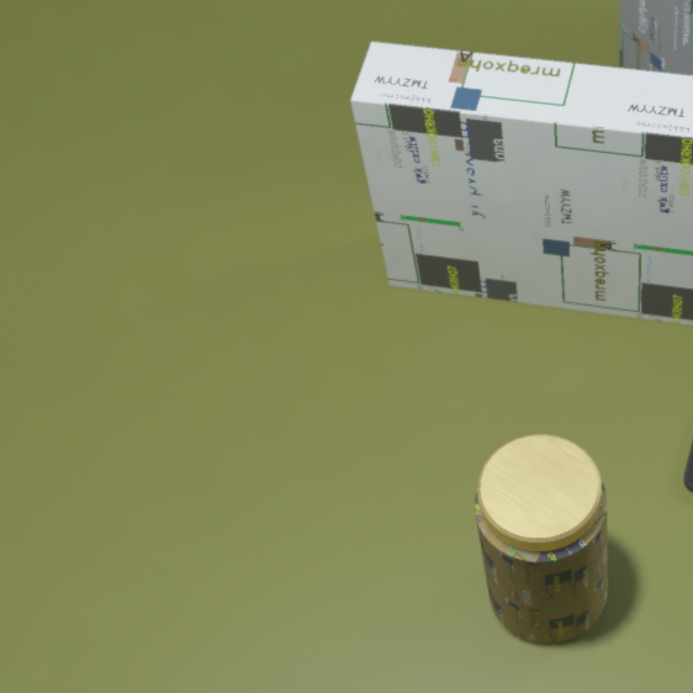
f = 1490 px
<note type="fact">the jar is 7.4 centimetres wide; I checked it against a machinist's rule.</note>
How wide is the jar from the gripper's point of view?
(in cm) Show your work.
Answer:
Physical size ≈ 7.4 cm (your figure)
So the width is 7.4 cm.
